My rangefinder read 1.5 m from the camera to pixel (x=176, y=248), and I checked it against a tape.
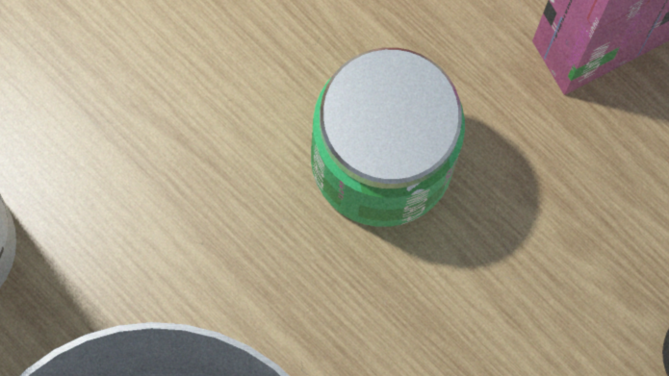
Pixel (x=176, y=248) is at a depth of 1.5 m.
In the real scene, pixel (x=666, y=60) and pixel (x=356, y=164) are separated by 0.29 m, point to point.
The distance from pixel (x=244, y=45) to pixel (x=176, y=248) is 0.16 m.
